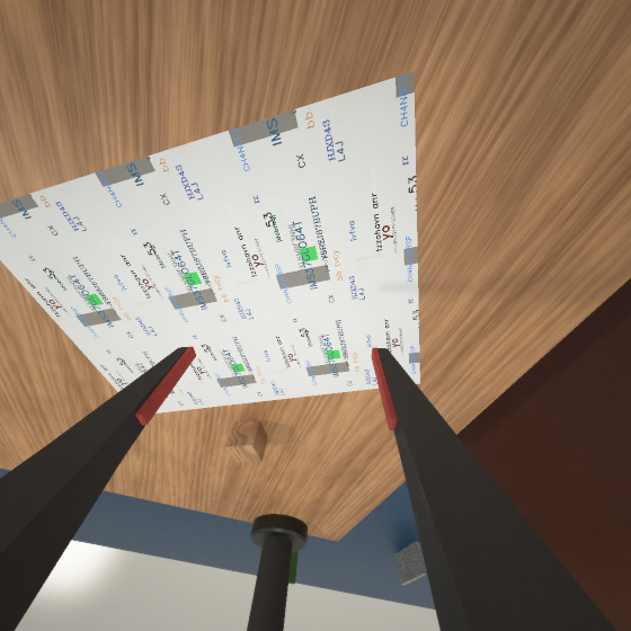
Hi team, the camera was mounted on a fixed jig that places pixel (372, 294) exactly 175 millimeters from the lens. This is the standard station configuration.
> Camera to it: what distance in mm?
175 millimeters
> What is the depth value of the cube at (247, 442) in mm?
236 millimeters
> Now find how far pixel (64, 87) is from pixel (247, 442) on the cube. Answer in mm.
275 millimeters
